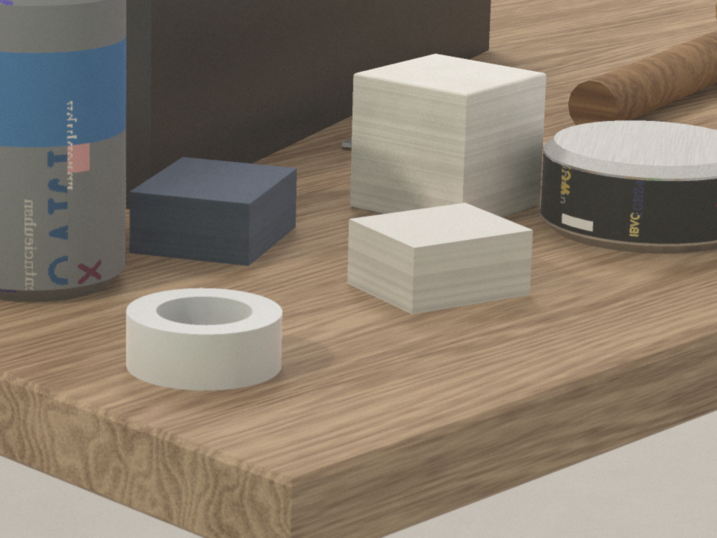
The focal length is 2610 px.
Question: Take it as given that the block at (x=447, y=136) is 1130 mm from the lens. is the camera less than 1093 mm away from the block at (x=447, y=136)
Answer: no

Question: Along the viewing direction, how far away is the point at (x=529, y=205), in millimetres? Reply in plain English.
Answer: In camera coordinates, the point at (x=529, y=205) has a depth of 1176 mm.

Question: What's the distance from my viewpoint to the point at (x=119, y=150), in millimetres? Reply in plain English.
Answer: In camera coordinates, the point at (x=119, y=150) has a depth of 1024 mm.

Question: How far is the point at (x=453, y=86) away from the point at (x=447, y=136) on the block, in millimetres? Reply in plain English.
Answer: The 3D distance between the point at (x=447, y=136) on the block and the point at (x=453, y=86) comes to 22 mm.

